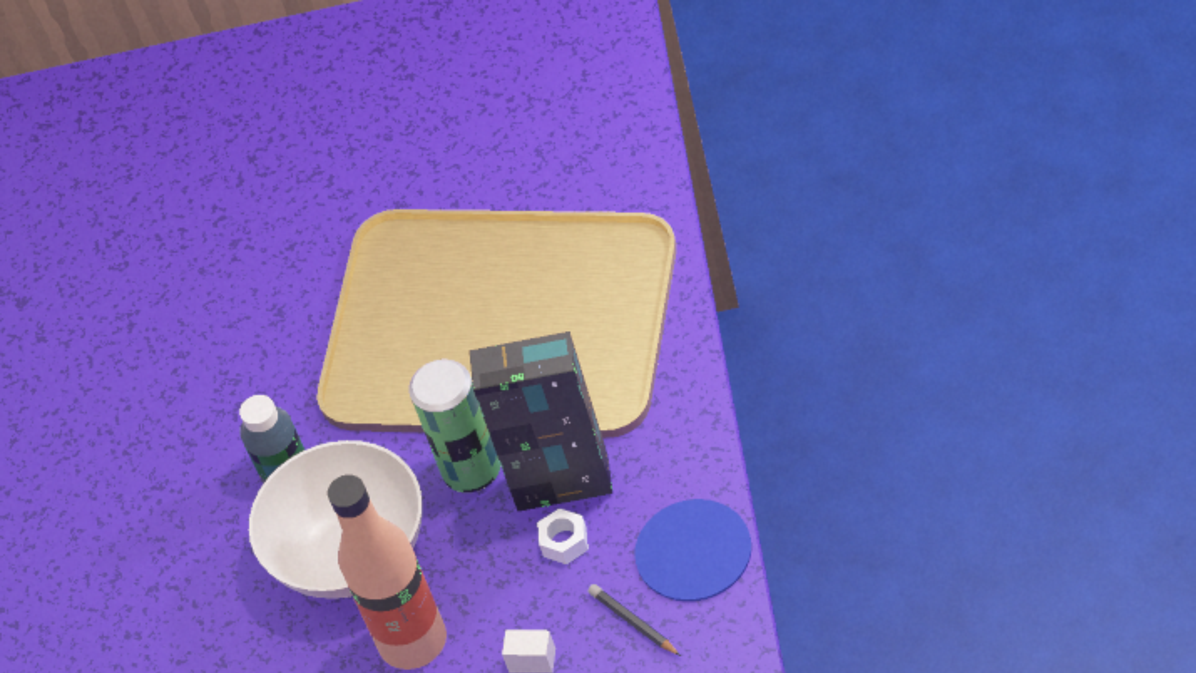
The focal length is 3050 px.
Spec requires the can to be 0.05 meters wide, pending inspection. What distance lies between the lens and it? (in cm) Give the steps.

Actual size ≈ 4.9 cm
Edges: (427, 436), (482, 417)
Size in the image = √((482 − 427)² + (436 − 417)²) = 58 px
Depth = focal length × actual size / size in the image = 3050 × 4.9 / 58 = 257.7 cm
